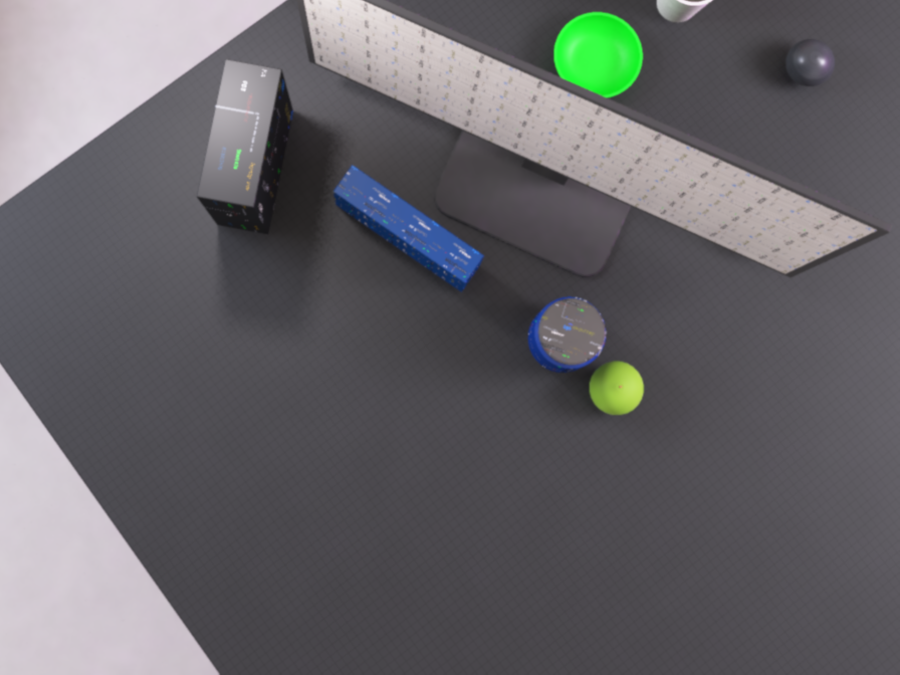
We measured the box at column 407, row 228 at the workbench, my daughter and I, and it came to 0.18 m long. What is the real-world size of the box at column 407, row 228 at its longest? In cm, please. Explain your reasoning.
Actual size = 18.0 cm (given)
Answer: 18.0 cm
